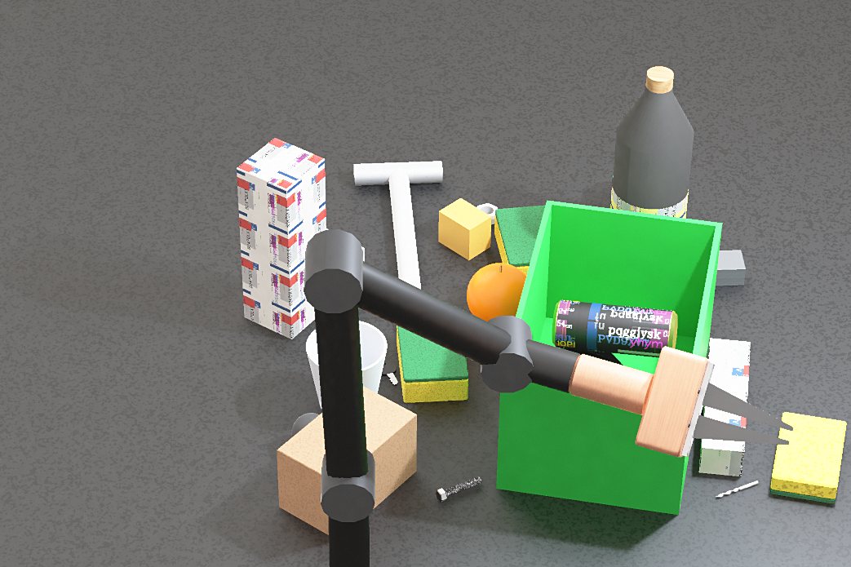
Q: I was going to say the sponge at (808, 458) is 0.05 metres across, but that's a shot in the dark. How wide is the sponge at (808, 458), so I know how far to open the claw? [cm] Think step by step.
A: Depth ~ 267.8 cm
Edge pixels: (776, 452), (841, 462)
Size in the image = sqrt((841 - 776)**2 + (462 - 452)**2) = 66 px
Focal length ~ 2450 px
Actual size = depth * size in the image / focal length = 267.8 * 66 / 2450 = 7.2 cm
